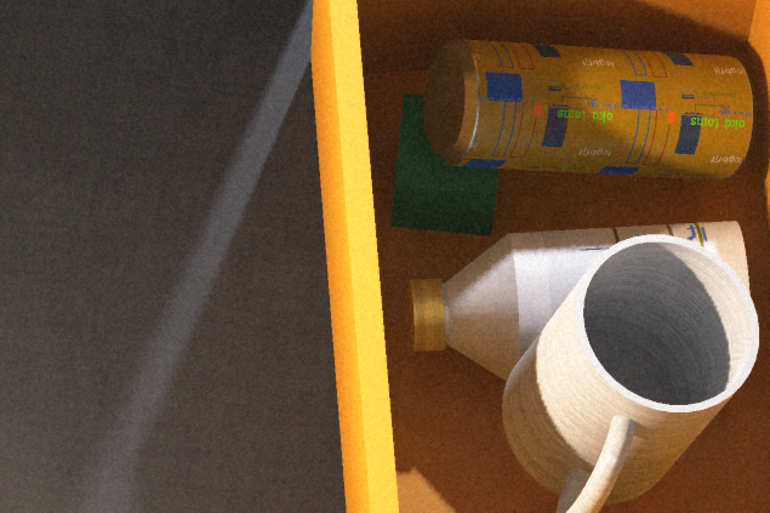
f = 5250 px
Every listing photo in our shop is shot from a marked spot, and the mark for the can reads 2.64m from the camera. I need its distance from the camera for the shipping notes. 2.64m.
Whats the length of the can 0.17m.
